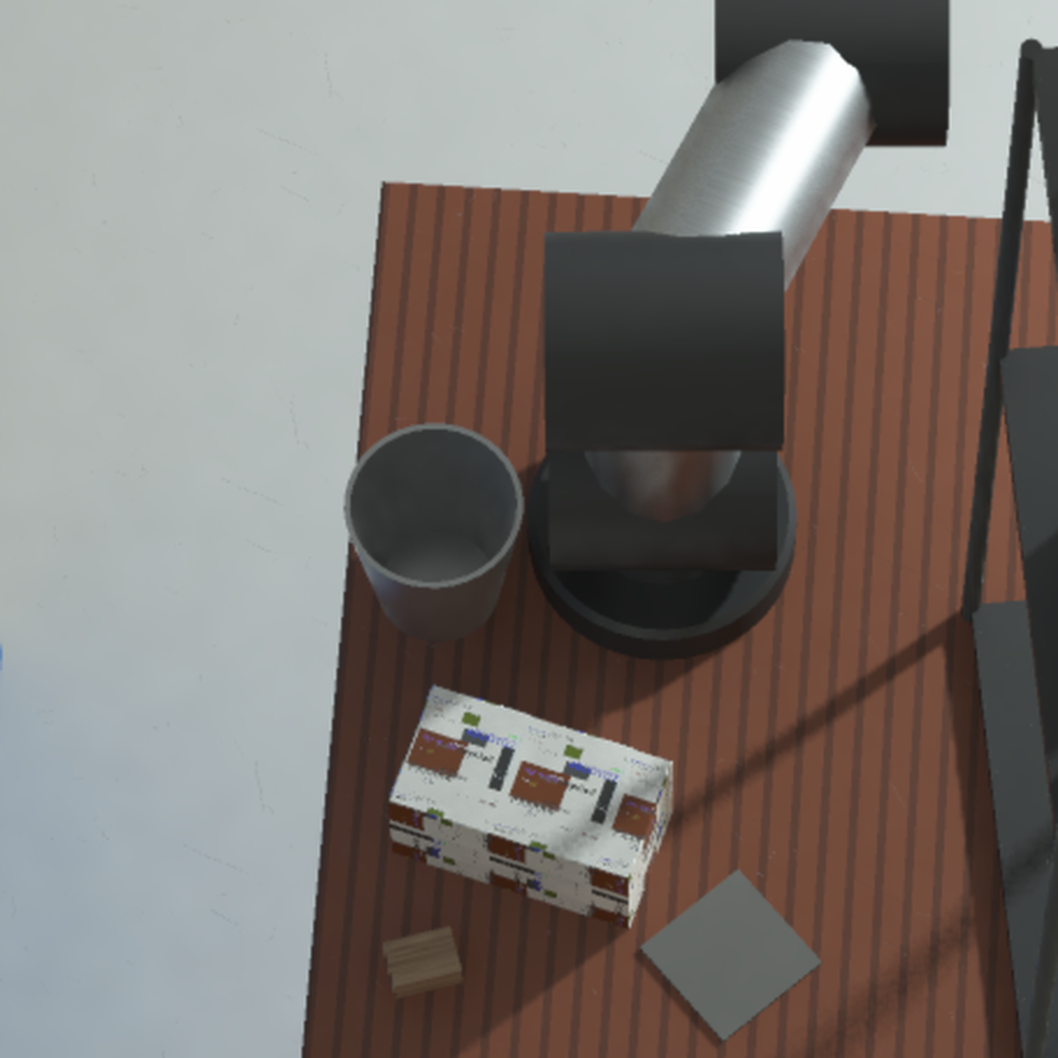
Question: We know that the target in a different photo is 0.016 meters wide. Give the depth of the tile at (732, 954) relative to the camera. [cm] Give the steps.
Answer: Physical size ≈ 6.3 cm
Opposite edges: (682, 997), (777, 914)
Size in the image = √((777 - 682)² + (997 - 914)²) = 126 px
Focal length ≈ 7060 px
Depth = focal length · physical size / size in the image = 7060 · 6.3 / 126 = 353.0 cm
